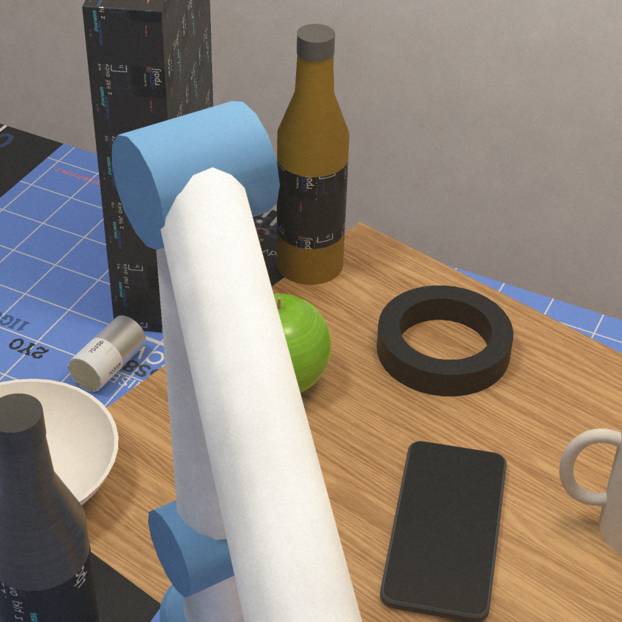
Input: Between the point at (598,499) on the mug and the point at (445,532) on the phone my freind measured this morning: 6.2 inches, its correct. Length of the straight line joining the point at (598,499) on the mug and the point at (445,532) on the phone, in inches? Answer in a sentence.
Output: Going straight from the point at (598,499) on the mug to the point at (445,532) on the phone covers 6.2 inches.
